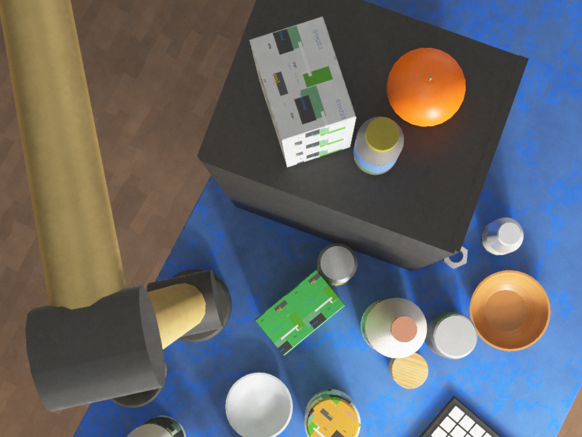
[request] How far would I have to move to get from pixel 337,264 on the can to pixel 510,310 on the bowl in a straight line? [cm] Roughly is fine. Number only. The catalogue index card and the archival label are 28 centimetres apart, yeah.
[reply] 29
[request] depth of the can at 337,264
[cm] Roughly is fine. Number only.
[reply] 139
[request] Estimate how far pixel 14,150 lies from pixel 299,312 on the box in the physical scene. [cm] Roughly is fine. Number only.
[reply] 124
